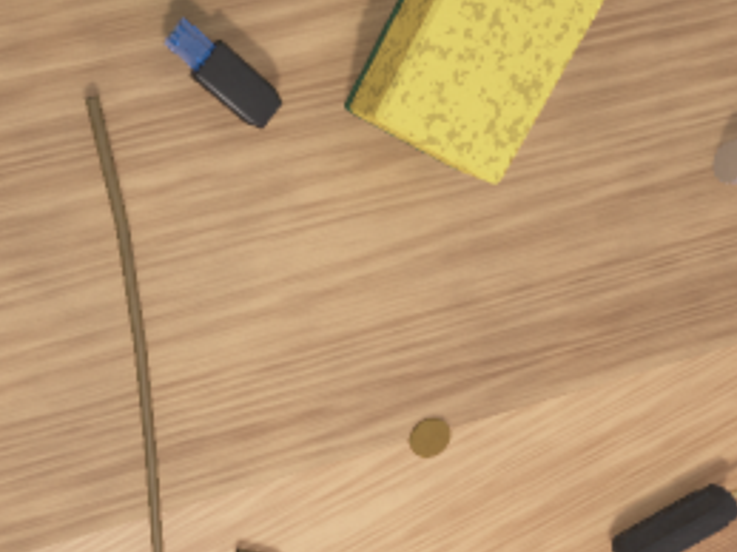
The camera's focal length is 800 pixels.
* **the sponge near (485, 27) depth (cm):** 30.2
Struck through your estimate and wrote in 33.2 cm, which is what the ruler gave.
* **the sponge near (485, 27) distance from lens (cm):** 33.2
